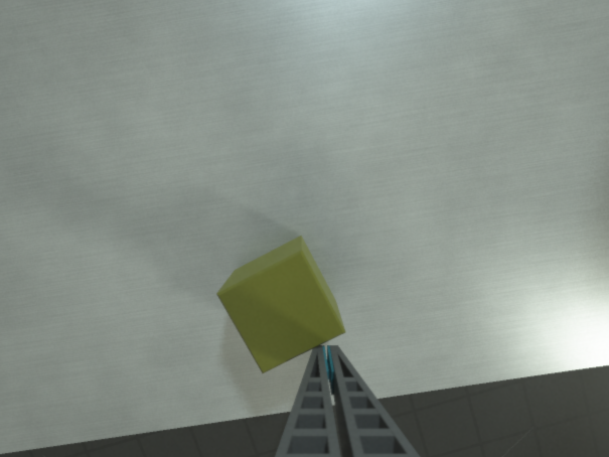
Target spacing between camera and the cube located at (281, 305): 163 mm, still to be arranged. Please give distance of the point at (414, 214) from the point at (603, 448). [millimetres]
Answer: Just about 160 mm.
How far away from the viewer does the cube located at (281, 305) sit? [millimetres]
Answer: Depth: 122 mm.
